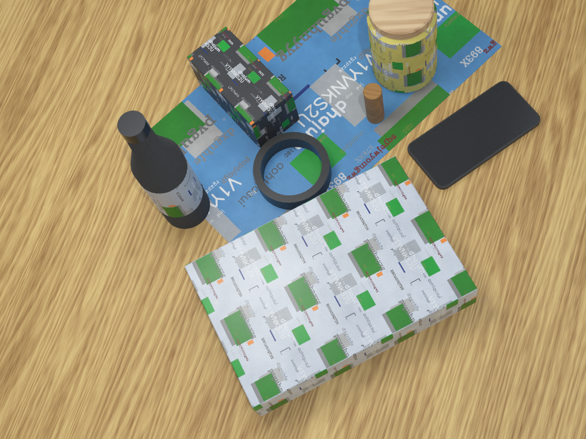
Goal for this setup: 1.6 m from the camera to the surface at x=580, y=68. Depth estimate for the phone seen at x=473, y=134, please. 1.137 m.
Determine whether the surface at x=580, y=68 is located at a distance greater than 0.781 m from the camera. Yes.
